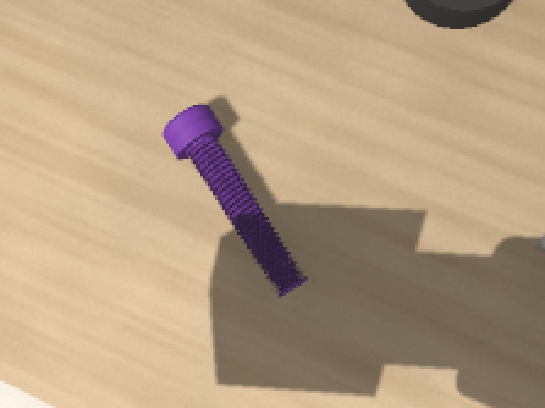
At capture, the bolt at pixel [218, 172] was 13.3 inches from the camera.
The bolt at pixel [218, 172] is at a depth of 13.3 inches.
